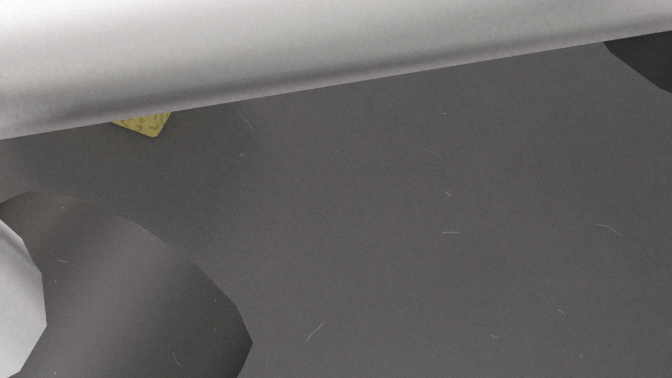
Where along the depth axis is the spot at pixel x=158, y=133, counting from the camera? About 83.3 cm.
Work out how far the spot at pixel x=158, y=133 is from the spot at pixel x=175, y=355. About 29.2 cm.
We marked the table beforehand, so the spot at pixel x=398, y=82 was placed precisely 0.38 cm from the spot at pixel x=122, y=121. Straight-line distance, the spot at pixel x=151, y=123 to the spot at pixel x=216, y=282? About 7.9 cm.
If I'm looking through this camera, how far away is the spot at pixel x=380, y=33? About 53.6 cm.
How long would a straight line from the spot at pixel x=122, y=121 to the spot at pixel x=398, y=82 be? About 12.4 cm, going by the photo. Is 0.38 cm a typo?
